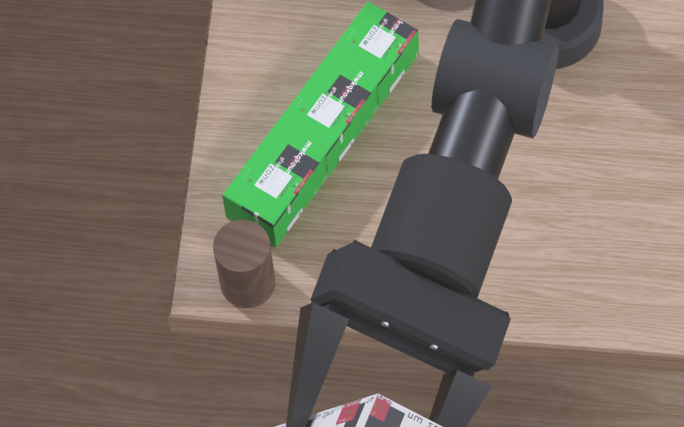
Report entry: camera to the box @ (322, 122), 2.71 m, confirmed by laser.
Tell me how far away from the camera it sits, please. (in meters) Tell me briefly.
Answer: The answer is 2.71 m.
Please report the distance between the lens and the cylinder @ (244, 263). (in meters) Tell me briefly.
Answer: It's 2.62 m away.
